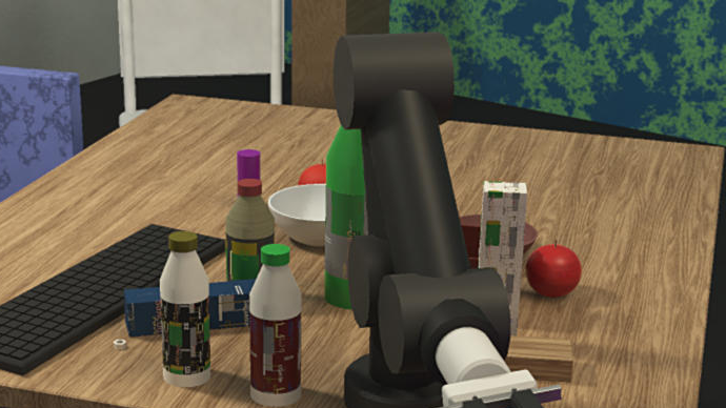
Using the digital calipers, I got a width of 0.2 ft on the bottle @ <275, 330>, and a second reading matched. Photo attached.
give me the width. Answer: 0.2 ft
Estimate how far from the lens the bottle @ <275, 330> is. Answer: 5.1 ft
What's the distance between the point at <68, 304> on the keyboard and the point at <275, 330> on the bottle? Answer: 1.3 ft
